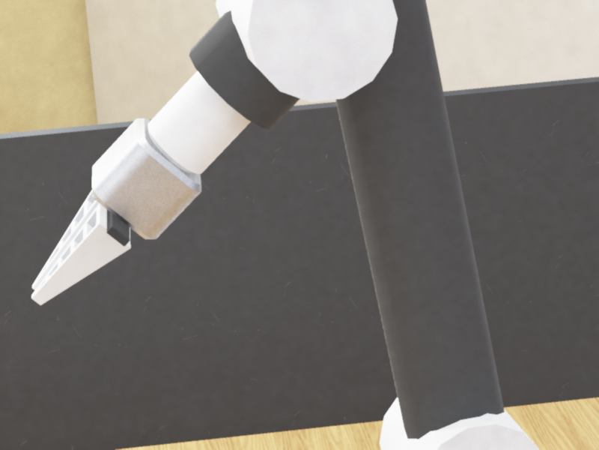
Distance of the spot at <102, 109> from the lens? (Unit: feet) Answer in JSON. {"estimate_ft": 20}
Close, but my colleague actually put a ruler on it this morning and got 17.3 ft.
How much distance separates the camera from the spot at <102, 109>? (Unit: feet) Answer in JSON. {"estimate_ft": 17.3}
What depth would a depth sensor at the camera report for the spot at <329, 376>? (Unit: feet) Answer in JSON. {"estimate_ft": 6.3}
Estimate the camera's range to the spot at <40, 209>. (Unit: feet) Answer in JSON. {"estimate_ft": 6.1}
